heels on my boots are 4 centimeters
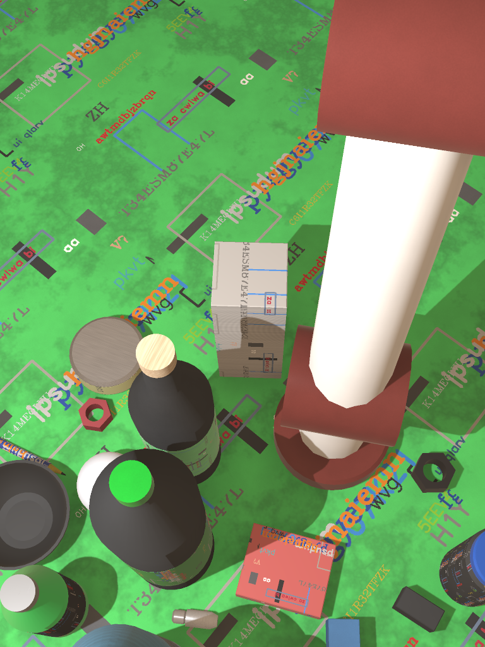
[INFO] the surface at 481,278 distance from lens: 97 centimeters
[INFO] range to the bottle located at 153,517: 59 centimeters
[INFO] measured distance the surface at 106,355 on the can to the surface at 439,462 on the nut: 38 centimeters
